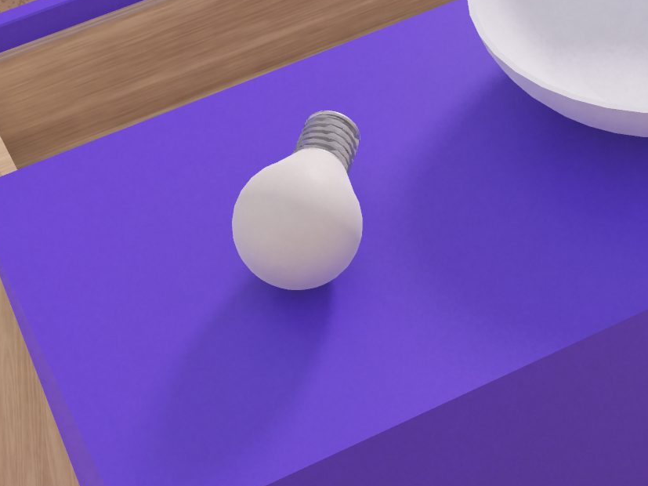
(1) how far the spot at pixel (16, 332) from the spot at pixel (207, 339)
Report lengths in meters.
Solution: Close to 0.492m.
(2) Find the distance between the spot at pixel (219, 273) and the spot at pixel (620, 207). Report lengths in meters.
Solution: Straight line: 0.174m.
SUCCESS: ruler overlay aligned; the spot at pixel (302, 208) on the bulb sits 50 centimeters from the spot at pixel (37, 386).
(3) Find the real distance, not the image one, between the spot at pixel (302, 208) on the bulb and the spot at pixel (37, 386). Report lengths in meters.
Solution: It comes to 0.5m.
